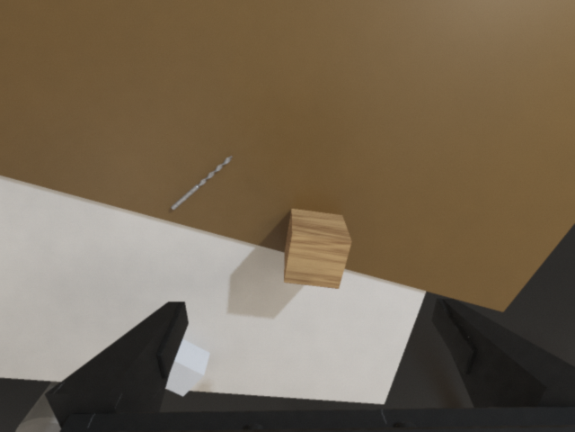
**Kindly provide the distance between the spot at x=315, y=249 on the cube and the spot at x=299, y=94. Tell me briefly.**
I'd say 0.093 m.

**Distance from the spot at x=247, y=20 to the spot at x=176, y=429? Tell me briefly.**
About 0.182 m, straight-line.

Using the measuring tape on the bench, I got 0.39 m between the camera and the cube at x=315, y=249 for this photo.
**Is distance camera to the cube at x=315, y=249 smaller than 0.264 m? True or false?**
false

